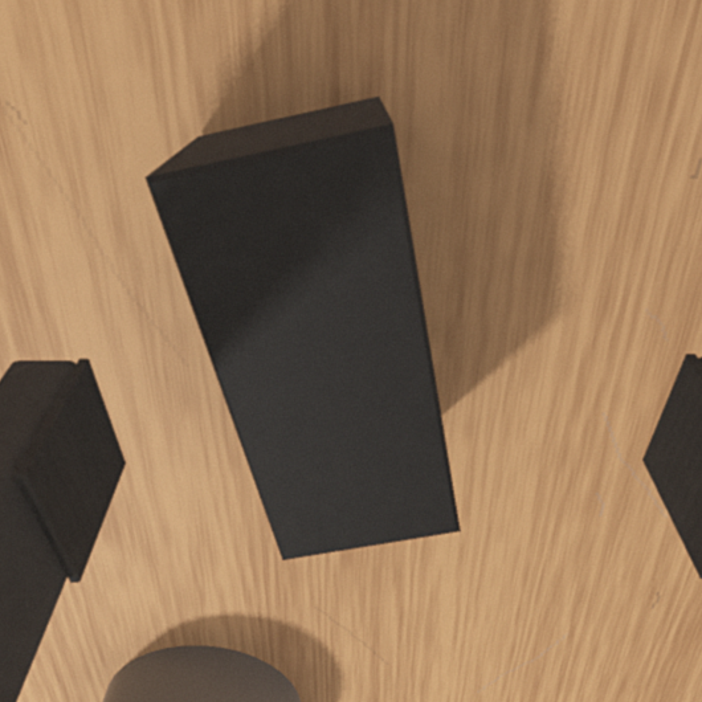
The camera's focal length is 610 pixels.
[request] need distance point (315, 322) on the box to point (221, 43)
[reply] Measured in 3D, the distance from point (315, 322) on the box to point (221, 43) is 0.053 metres.
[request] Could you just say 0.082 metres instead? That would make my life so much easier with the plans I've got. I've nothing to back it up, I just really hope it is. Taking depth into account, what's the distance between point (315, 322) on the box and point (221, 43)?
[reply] Going straight from point (315, 322) on the box to point (221, 43) covers 0.053 metres.
